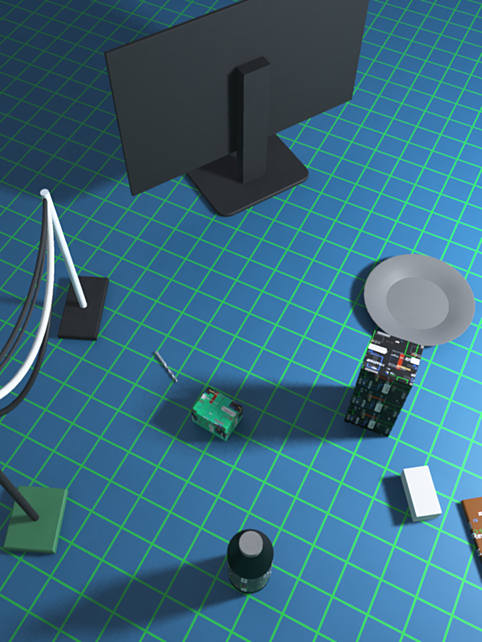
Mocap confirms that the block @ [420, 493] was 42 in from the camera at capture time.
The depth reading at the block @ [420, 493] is 42 in.
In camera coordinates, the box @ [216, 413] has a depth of 44 in.
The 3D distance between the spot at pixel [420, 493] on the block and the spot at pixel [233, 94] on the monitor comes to 29.5 in.
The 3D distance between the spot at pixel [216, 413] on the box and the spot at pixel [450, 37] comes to 44.8 in.
